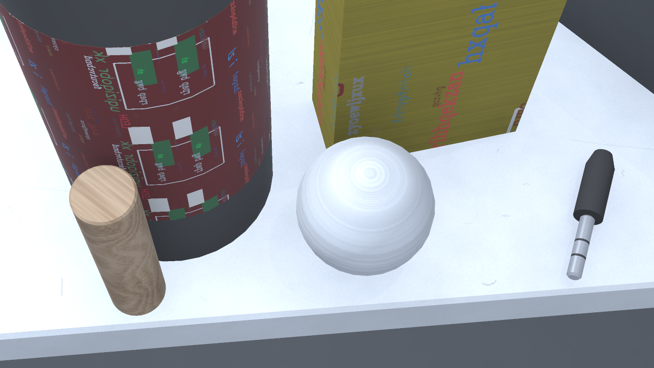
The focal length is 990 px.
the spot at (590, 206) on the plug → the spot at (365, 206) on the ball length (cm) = 11
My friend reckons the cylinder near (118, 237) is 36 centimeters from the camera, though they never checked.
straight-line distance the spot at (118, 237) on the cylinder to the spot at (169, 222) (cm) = 5
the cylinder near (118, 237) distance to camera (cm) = 34
